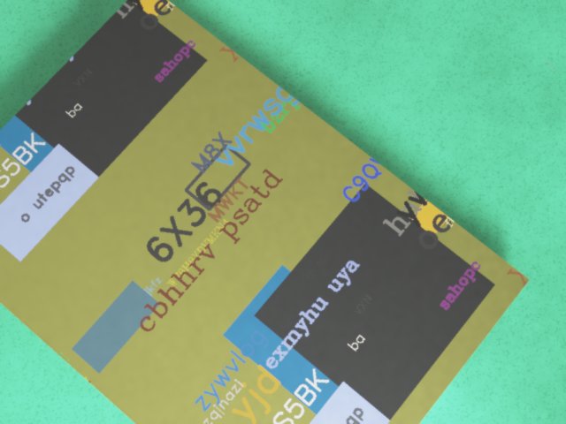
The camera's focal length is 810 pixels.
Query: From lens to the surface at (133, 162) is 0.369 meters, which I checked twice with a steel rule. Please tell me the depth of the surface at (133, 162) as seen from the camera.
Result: 0.369 meters
